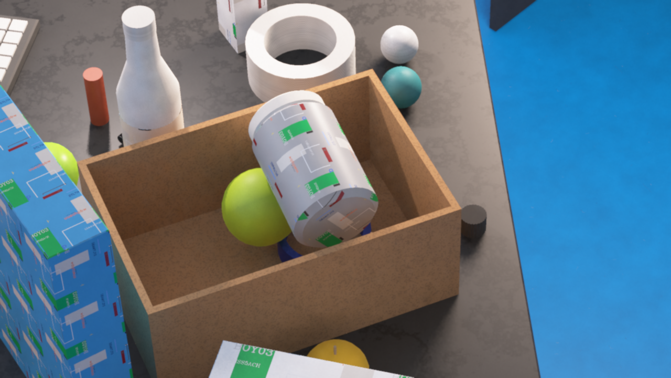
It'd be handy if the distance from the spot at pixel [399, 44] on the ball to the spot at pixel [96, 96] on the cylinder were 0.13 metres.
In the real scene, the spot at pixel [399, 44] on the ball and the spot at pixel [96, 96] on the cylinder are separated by 0.32 metres, point to point.
